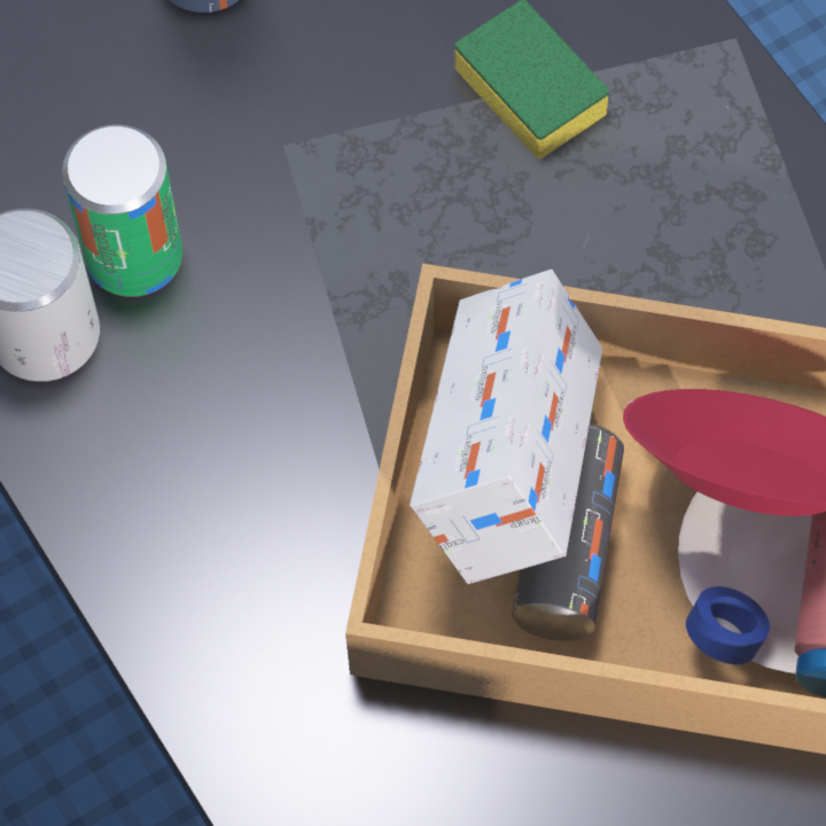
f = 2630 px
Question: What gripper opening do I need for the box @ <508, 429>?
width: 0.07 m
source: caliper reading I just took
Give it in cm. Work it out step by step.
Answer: Real size ≈ 7.0 cm (as stated)
There's nothing to calculate: the width is 7.0 cm.
